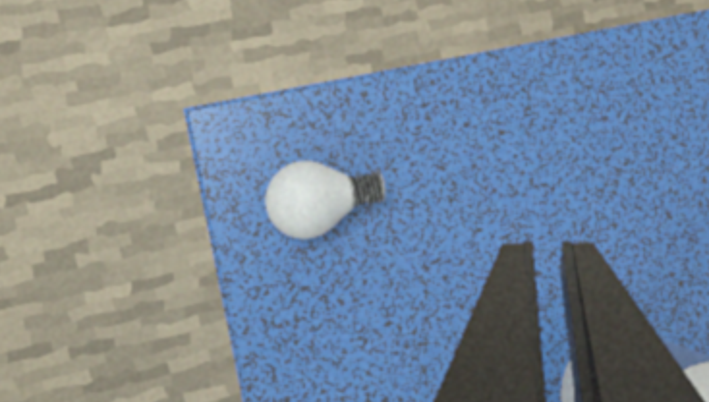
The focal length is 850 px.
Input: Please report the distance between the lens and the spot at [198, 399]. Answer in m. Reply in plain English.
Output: Seen from the camera, the spot at [198, 399] lies at a depth of 1.29 m.
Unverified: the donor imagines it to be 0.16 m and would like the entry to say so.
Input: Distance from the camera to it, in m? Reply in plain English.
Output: The camera depth at the spot at [198, 399] is 1.29 m.
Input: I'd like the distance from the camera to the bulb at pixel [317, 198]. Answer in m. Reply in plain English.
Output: Relative to the camera, the bulb at pixel [317, 198] sits at a depth of 0.35 m.
